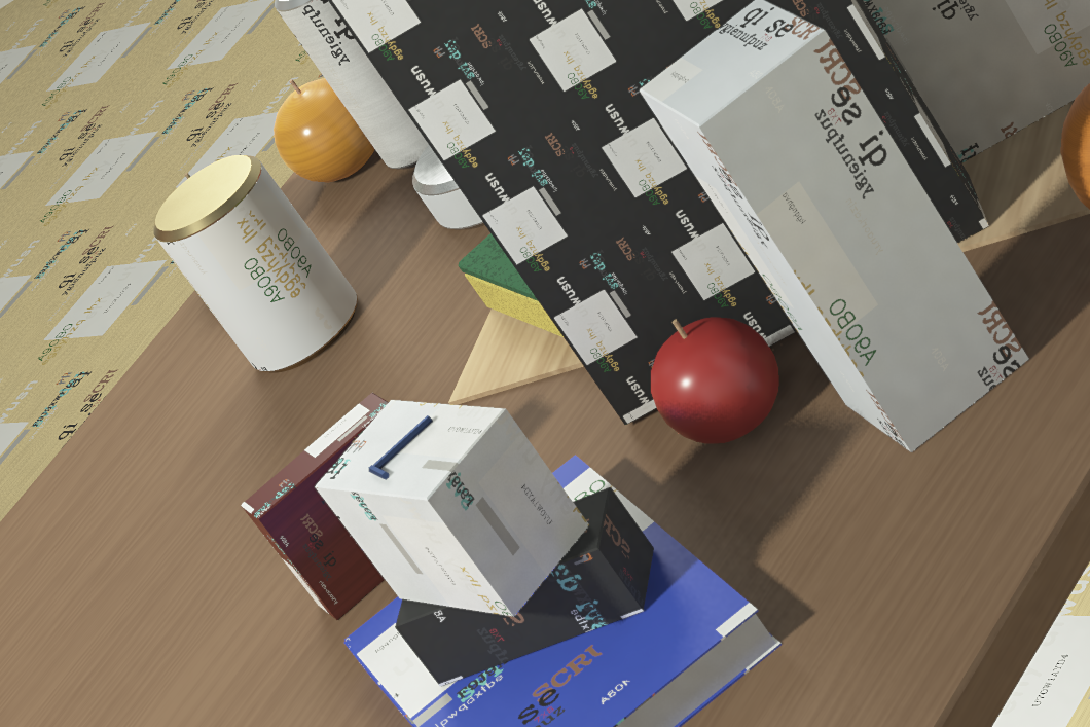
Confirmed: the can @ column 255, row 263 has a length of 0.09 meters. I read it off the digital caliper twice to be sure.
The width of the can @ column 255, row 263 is 0.05 meters.
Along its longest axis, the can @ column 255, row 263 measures 0.09 meters.
